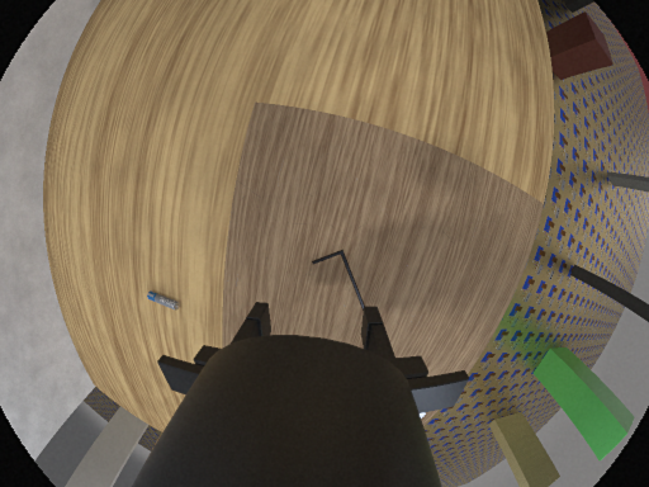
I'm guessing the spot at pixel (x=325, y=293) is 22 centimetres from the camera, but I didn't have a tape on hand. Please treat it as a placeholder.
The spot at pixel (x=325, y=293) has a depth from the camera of 20 centimetres.
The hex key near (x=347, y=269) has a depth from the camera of 19 centimetres.
